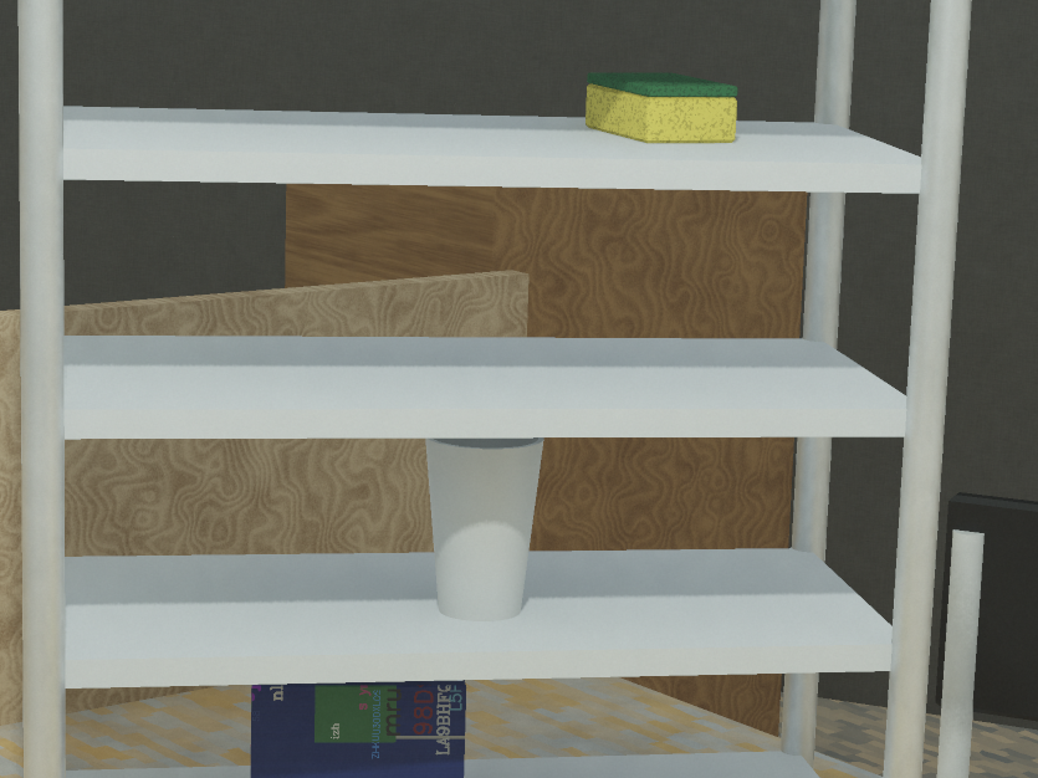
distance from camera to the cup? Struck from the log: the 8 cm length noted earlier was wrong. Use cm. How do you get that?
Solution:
Physical span ≈ 10.5 cm
Opposite edges: (484, 438), (484, 620)
Span in pixels = 620 − 438 = 182 px
Focal length ≈ 2890 px
Depth = focal length × physical span ÷ span in pixels = 2890 × 10.5 ÷ 182 = 166.7 cm
